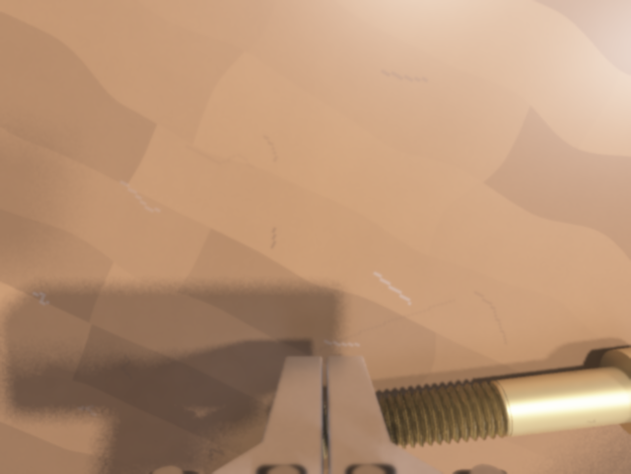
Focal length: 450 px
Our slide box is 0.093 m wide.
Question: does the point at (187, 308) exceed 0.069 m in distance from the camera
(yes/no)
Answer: yes

